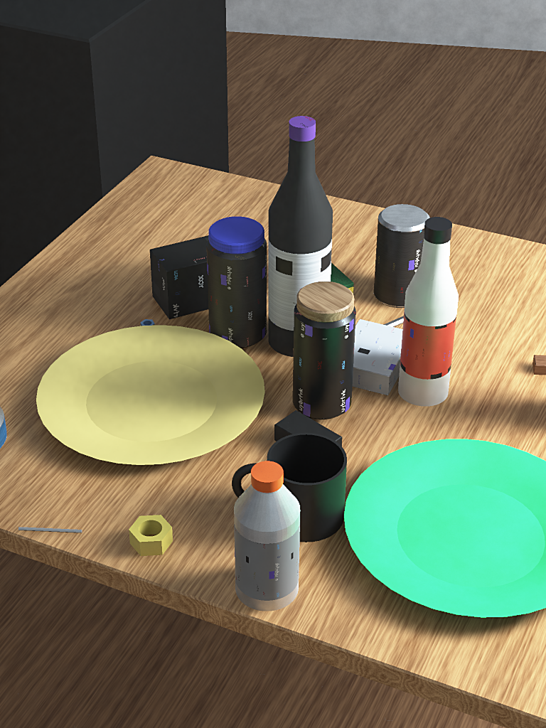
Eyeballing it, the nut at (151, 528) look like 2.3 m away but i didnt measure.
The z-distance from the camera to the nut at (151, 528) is 1.35 m.
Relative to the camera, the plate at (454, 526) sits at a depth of 1.36 m.
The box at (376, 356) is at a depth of 1.56 m.
